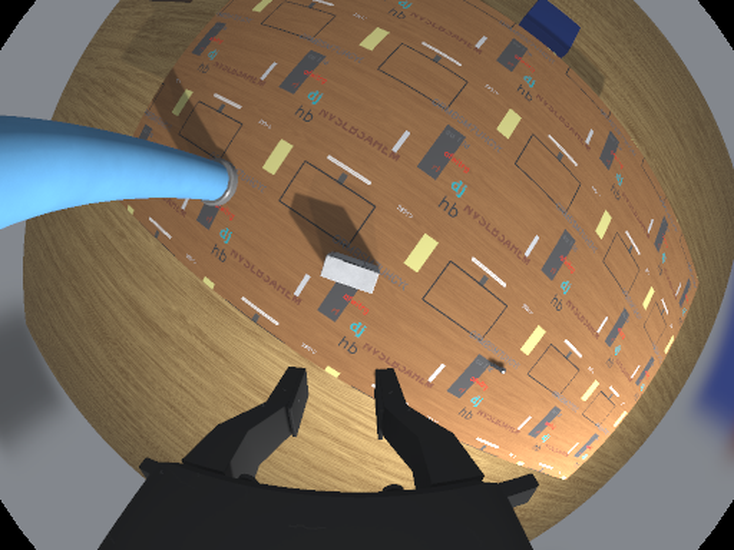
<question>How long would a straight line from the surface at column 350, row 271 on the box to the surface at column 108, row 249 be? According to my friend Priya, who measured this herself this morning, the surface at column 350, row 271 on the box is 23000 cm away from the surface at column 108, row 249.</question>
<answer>That 23000 cm doesn't fit this picture. I'd estimate 236.8 cm.</answer>
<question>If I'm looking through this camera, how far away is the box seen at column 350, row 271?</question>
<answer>Roughly 39.4 cm</answer>
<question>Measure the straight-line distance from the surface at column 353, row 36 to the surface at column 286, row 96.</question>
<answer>Roughly 18.3 cm</answer>
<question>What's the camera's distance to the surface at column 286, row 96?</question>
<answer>Roughly 40.1 cm</answer>
